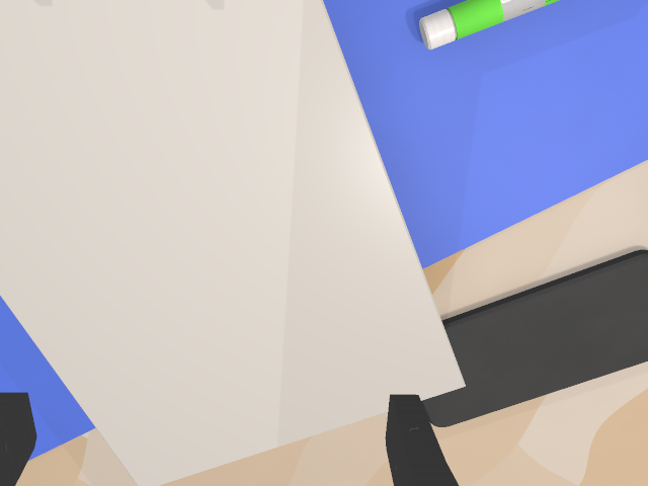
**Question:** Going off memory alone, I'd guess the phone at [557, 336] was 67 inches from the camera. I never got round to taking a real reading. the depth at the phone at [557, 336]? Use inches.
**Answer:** 14.1

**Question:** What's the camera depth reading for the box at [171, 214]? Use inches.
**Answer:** 9.3

